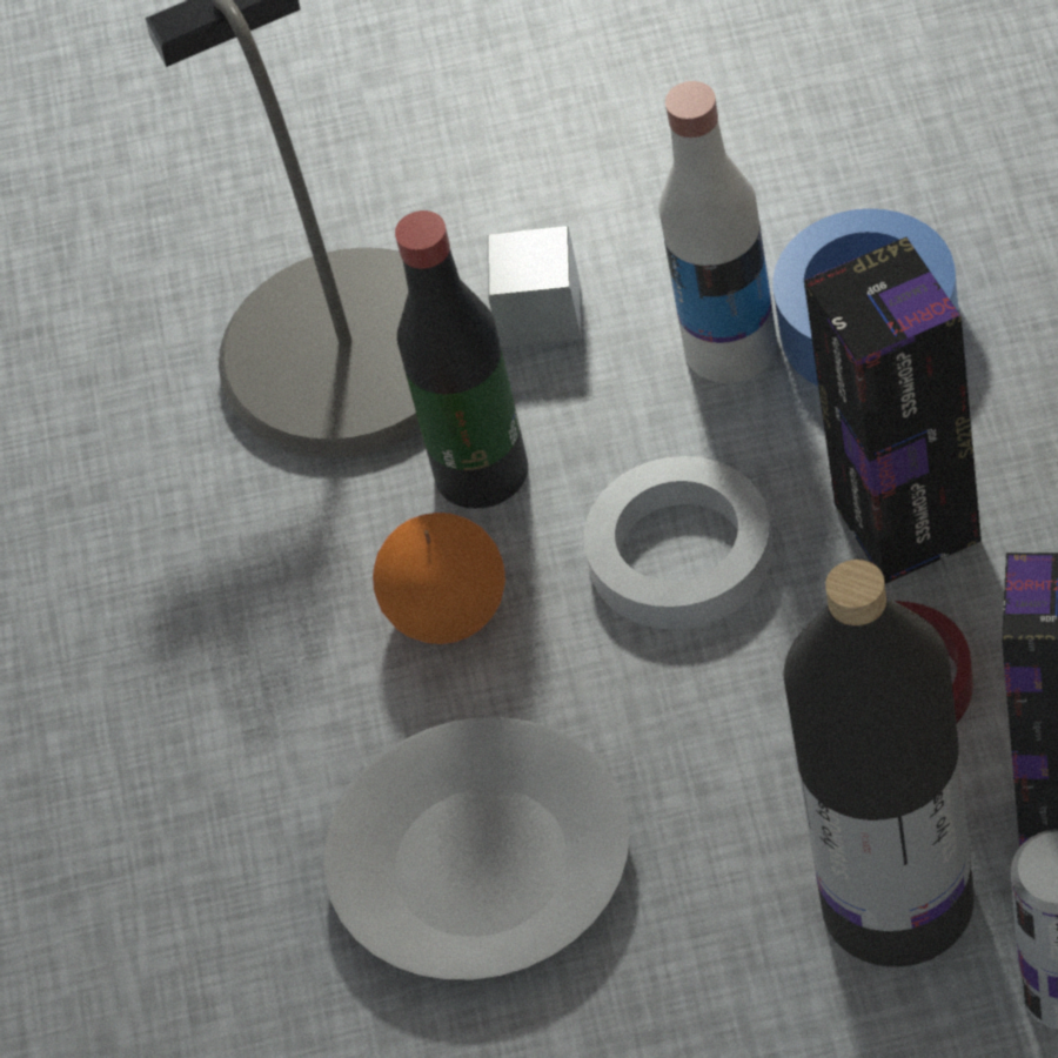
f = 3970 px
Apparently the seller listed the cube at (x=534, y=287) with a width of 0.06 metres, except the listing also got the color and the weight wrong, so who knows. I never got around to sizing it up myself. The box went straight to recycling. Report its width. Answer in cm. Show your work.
Distance ≈ 251.0 cm
Edges: (488, 291), (578, 282)
Size in pixels = √((578 - 488)² + (291 - 282)²) = 90 px
Real size = distance · size in pixels / focal length = 251.0 · 90 / 3970 = 5.7 cm
